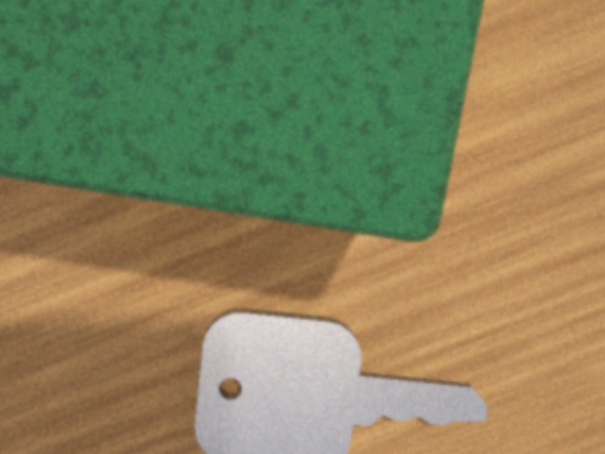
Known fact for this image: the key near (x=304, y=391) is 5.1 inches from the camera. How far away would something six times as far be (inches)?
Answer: 30.6 inches
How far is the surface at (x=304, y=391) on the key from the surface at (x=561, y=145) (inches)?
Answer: 2.4 inches
